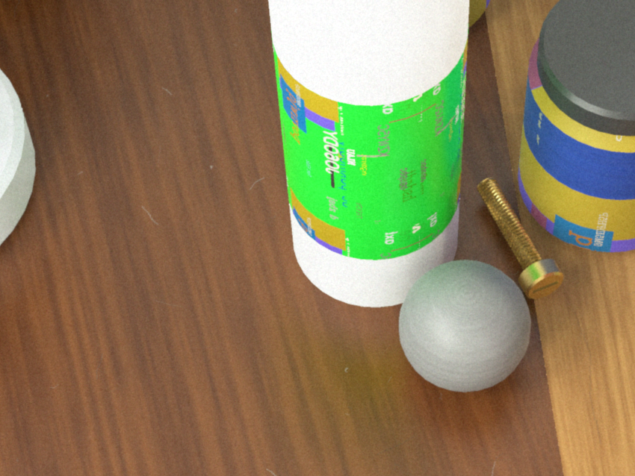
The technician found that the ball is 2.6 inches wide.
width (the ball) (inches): 2.6
